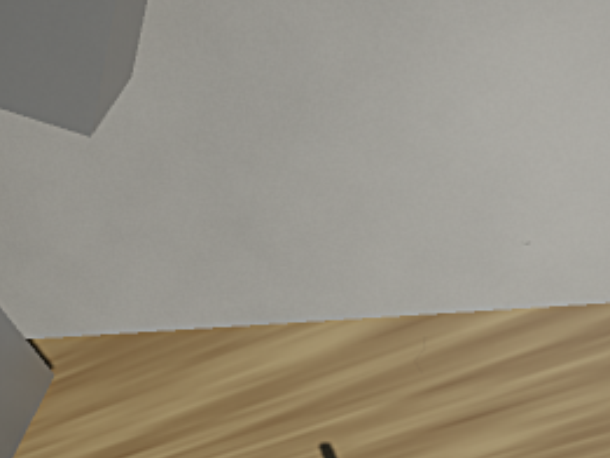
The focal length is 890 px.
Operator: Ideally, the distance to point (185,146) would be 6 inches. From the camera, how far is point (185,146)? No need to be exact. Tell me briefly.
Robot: Looks like 8 inches.
